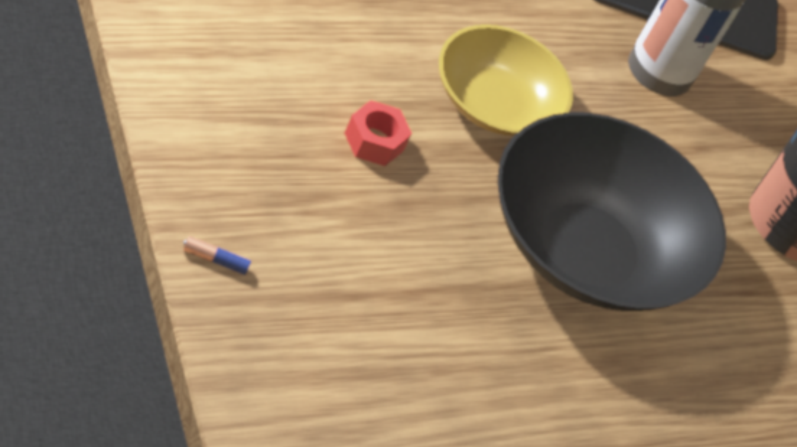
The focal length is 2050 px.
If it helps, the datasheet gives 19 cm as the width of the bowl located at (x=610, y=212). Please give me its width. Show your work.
Real size: about 19.0 cm (from the question)
There's nothing to calculate: the width is 19.0 cm.
